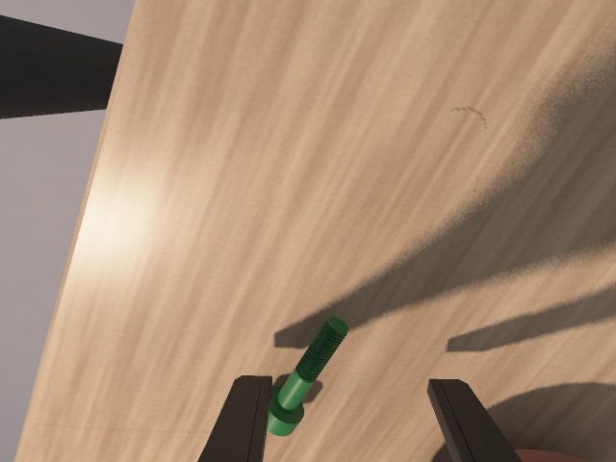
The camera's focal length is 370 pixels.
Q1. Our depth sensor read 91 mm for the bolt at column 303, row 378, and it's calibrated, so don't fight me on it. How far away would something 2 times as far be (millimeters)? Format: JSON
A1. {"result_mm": 182}

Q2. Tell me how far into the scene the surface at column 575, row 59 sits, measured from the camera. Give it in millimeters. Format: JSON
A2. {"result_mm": 73}

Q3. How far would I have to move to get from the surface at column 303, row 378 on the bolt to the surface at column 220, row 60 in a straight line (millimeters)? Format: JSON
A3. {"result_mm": 74}

